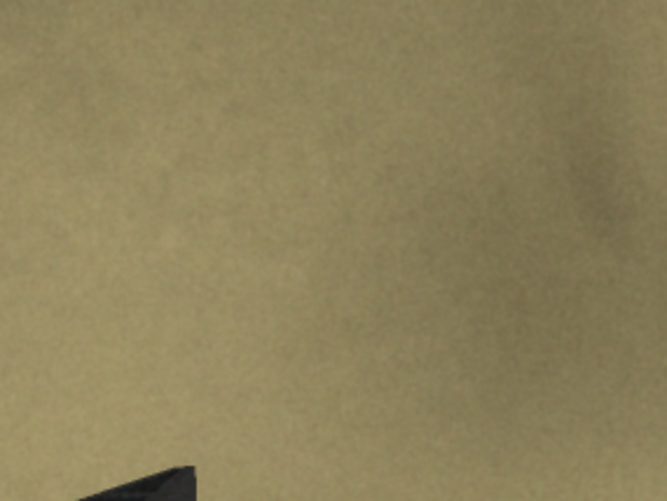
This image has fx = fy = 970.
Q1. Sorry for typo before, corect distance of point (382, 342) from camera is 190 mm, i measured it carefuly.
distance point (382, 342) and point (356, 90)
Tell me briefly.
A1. Measured in 3D, the distance from point (382, 342) to point (356, 90) is 49 mm.

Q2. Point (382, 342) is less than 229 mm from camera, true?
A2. Yes.

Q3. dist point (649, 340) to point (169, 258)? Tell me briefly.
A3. Between point (649, 340) and point (169, 258), the distance is 96 mm.

